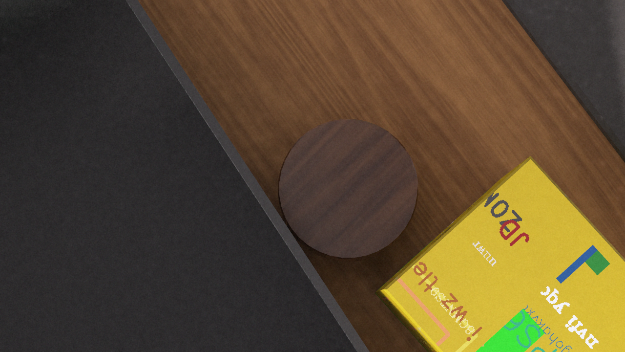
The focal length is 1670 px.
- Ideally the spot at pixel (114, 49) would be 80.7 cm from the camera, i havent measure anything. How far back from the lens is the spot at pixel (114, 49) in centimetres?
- Seen from the camera, the spot at pixel (114, 49) lies at a depth of 62.8 cm.
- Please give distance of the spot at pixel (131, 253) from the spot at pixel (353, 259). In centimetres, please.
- Between the spot at pixel (131, 253) and the spot at pixel (353, 259), the distance is 8.5 cm.
